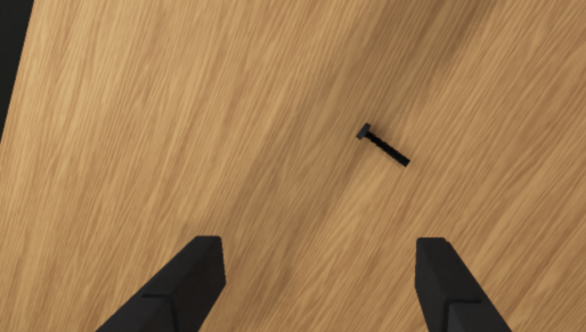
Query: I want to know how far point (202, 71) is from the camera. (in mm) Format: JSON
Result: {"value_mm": 392}
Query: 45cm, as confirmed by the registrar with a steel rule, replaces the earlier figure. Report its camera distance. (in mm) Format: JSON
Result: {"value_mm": 450}
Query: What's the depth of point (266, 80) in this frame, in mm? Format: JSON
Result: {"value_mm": 430}
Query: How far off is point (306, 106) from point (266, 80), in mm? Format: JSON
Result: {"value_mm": 59}
